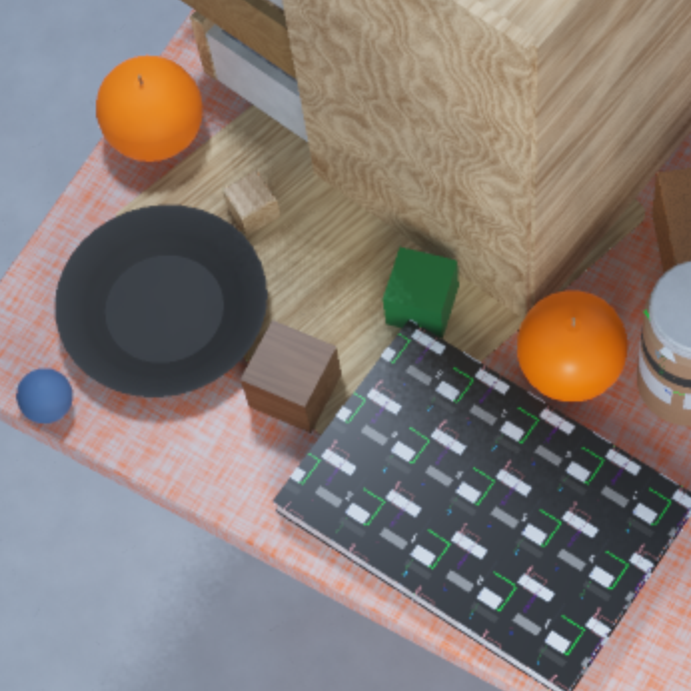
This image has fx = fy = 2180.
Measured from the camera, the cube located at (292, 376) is 5 feet away.
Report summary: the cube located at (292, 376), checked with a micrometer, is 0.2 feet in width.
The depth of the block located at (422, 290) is 5.3 feet.
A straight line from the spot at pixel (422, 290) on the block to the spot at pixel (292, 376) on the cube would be 0.4 feet long.
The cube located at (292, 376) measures 0.2 feet across.
